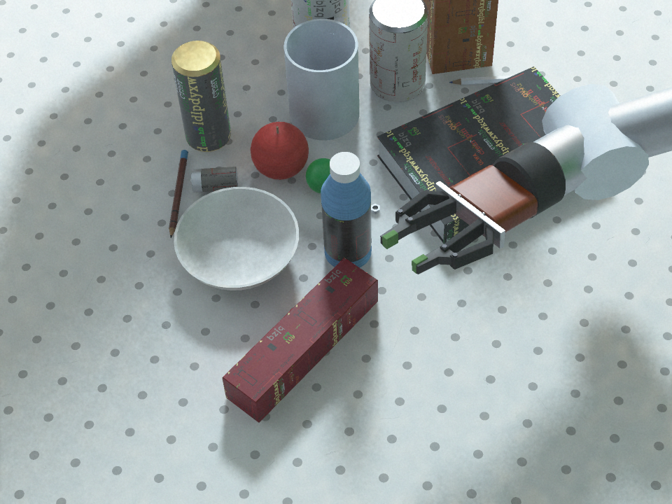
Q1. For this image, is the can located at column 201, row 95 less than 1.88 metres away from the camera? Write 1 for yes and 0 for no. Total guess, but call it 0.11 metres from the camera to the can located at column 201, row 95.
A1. 1

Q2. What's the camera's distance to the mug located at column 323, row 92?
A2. About 1.46 metres

